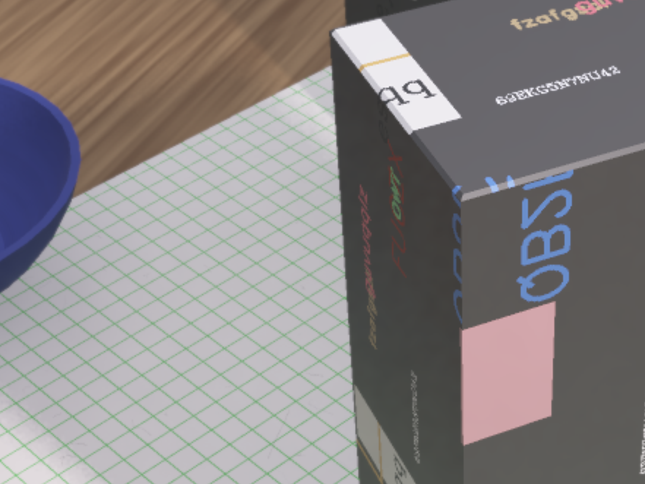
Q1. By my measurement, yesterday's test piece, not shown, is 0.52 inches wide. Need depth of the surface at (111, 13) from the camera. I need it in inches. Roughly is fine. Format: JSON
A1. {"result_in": 27}

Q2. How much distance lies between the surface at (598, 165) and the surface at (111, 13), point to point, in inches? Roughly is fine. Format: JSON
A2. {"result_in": 17}

